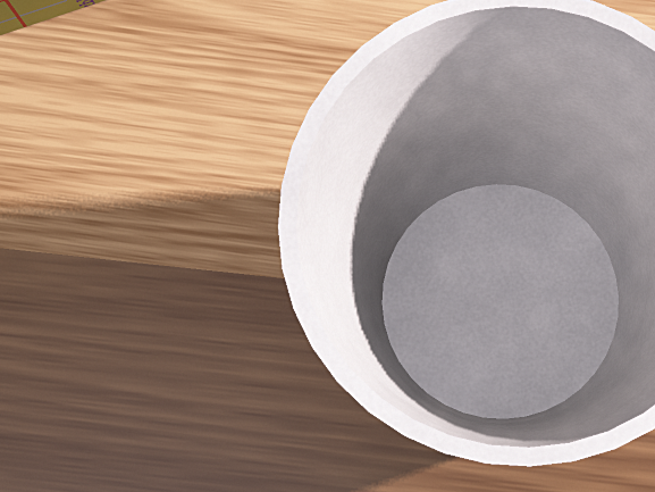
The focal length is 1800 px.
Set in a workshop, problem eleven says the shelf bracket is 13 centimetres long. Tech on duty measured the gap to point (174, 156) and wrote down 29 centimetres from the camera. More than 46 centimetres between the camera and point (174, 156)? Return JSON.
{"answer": false}
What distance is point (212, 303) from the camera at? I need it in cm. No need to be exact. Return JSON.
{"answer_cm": 29}
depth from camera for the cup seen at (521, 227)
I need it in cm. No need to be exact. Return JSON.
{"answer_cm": 28}
